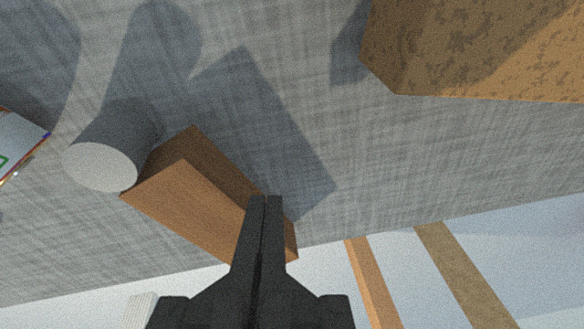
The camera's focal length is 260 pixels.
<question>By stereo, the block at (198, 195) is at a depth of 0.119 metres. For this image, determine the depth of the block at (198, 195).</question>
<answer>0.119 metres</answer>
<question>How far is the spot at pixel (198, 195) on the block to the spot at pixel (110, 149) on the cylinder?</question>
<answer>about 0.039 metres</answer>
